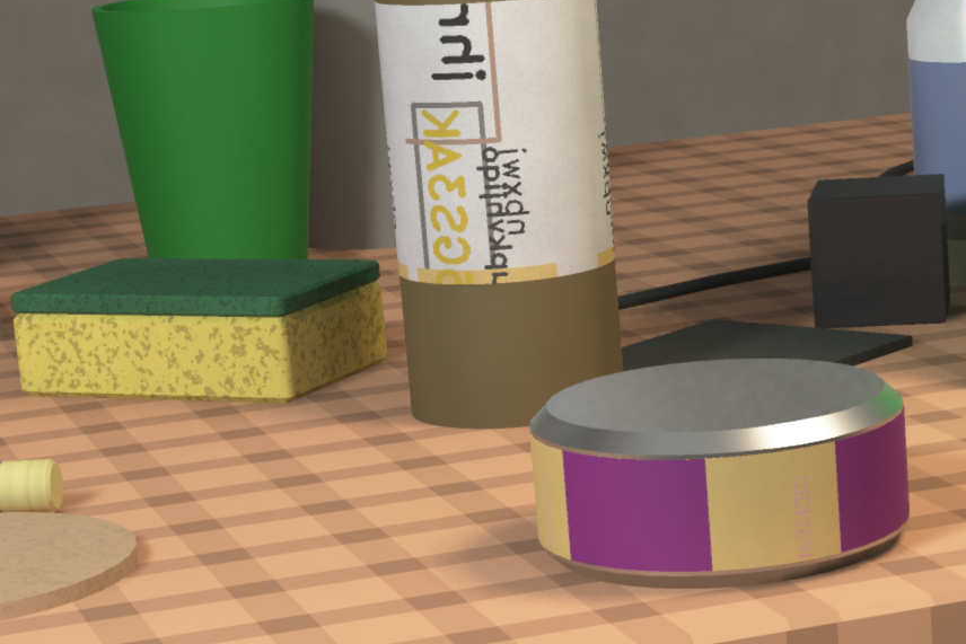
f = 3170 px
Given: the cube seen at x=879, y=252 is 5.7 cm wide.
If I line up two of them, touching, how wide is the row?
That would be 11.4 cm.
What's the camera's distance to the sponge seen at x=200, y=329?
The camera is 126 cm from the sponge seen at x=200, y=329.
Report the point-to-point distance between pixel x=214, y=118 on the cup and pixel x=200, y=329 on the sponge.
It comes to 25.8 cm.
